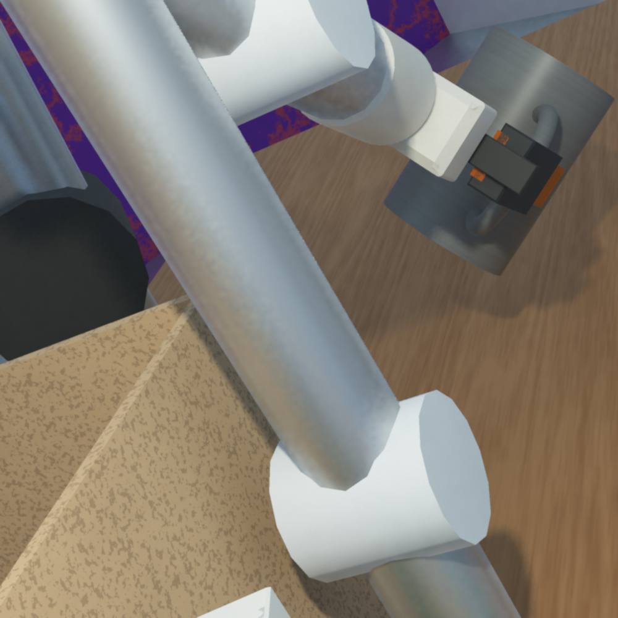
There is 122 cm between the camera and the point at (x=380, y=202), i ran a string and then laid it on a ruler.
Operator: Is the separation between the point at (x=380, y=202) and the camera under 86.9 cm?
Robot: no
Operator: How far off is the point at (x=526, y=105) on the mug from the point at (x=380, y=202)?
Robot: roughly 51.4 cm
